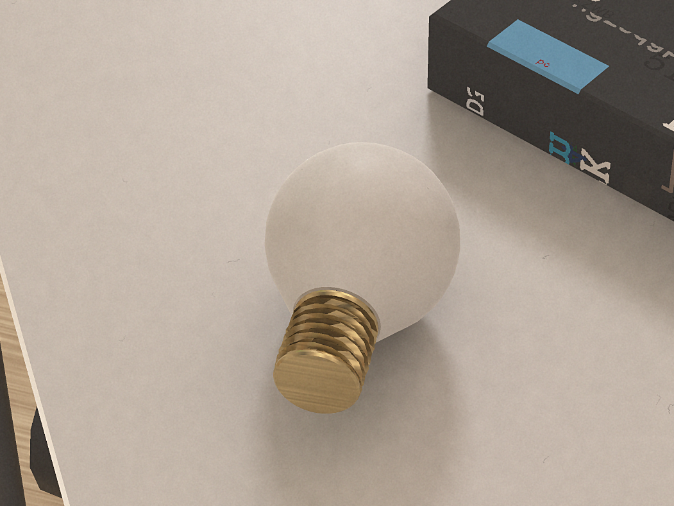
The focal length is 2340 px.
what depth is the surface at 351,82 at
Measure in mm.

519 millimetres

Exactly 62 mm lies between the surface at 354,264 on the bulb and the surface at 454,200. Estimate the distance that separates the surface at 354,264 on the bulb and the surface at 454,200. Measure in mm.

62 millimetres

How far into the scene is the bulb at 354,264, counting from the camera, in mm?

437 millimetres

